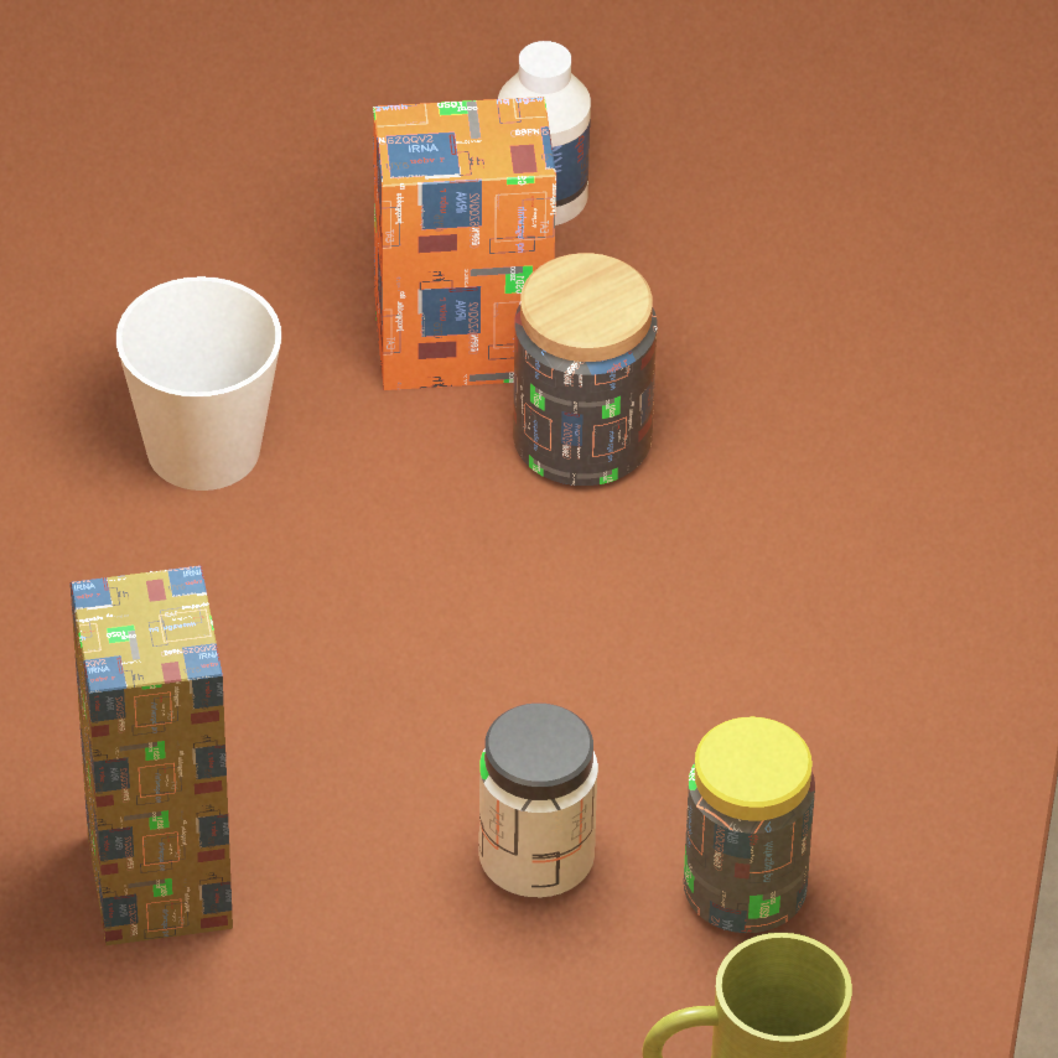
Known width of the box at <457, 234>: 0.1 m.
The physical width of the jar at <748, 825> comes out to 0.06 m.
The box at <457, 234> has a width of 0.1 m.
